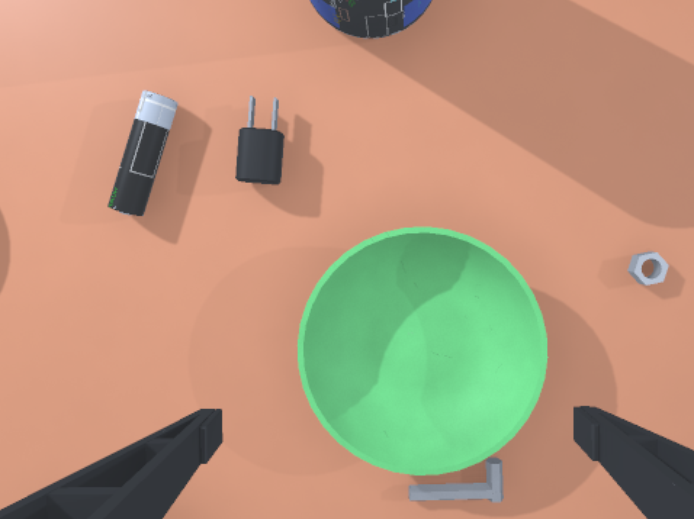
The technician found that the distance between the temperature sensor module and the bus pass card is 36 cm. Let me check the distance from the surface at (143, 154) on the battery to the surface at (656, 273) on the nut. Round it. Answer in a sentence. The segment joining the surface at (143, 154) on the battery and the surface at (656, 273) on the nut has a length of 28 cm.
